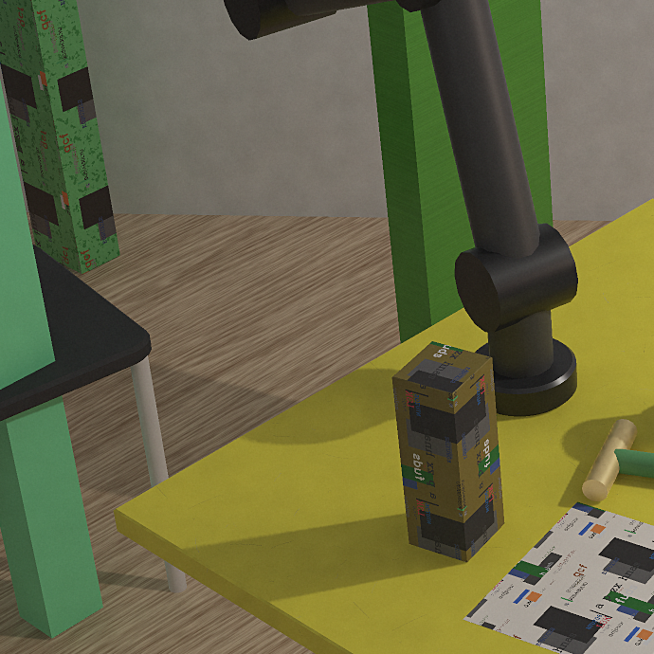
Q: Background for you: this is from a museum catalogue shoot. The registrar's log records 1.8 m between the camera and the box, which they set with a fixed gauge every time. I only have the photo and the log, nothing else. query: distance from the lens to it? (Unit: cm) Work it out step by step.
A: Distance = 180.0 cm (given)
No estimate is needed, so the answer is 180.0 cm.
